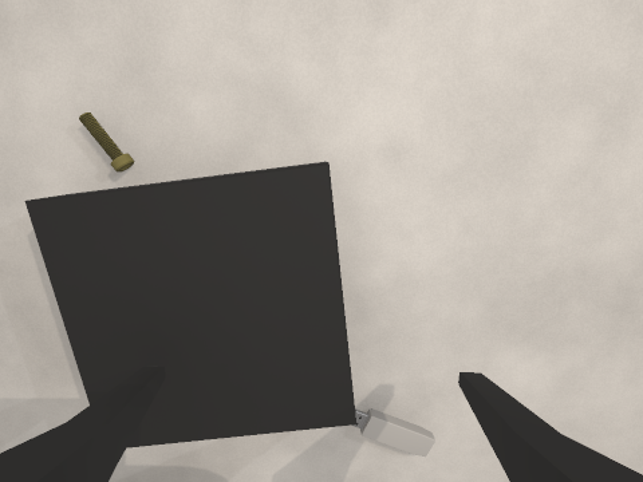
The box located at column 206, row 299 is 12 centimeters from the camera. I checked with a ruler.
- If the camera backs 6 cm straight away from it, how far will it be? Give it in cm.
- 18 cm
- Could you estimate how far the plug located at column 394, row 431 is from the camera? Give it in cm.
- 15.7 cm
